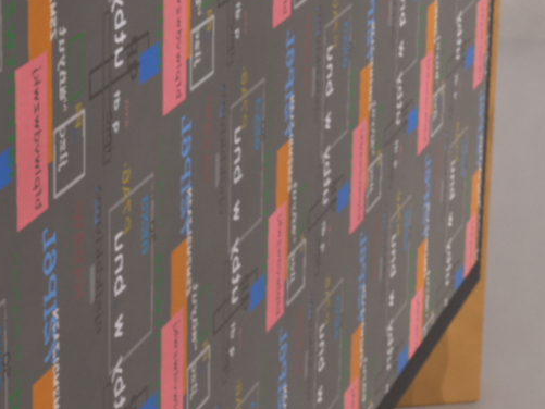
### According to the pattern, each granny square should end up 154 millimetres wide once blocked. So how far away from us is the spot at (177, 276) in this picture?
About 542 millimetres

